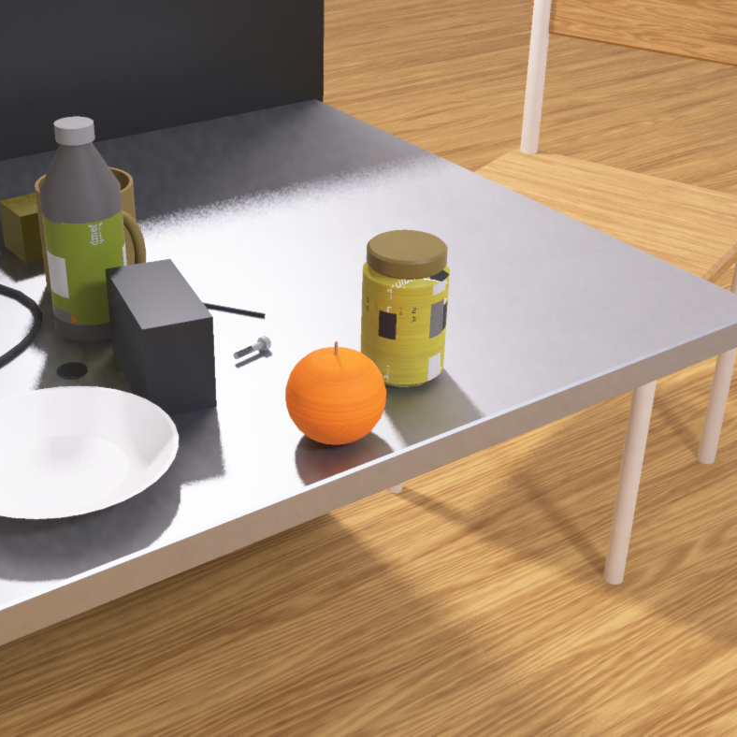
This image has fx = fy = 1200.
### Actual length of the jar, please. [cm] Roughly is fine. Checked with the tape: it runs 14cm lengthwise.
14cm.

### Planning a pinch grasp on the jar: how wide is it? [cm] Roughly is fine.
About 7cm.

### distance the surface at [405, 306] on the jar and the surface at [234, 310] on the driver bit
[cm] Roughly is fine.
About 24cm.

